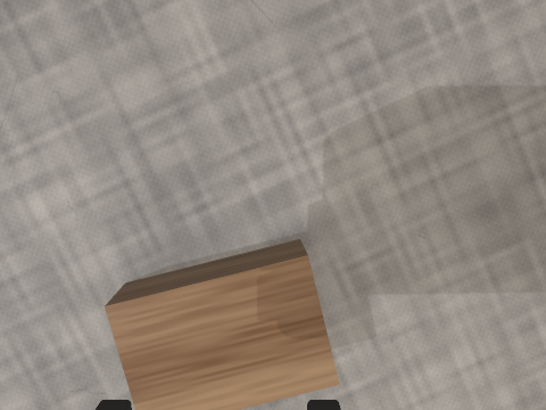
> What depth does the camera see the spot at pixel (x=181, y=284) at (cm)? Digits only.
16.4
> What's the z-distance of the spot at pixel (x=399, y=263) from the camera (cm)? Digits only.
19
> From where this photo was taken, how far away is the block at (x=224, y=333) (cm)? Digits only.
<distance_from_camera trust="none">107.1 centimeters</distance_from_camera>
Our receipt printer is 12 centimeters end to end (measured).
16.2
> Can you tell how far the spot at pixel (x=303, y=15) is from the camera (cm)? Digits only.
17.7
